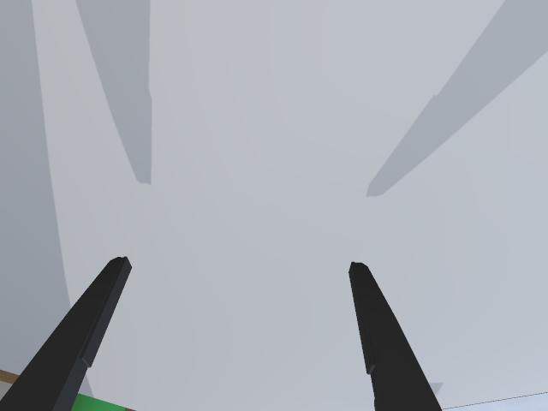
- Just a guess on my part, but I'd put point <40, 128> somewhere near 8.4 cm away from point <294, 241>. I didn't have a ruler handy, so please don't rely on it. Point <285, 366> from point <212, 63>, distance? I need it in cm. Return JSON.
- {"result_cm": 18.8}
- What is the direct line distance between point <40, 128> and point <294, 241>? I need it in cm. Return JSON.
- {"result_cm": 8.1}
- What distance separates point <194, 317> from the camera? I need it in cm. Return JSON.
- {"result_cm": 16.1}
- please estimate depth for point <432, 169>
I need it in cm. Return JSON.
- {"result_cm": 8.9}
